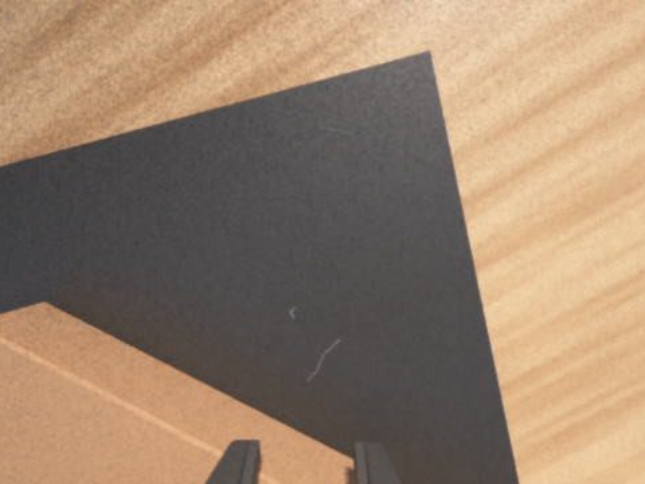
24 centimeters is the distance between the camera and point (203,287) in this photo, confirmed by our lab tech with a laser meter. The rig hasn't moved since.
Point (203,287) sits 24 centimeters from the camera.
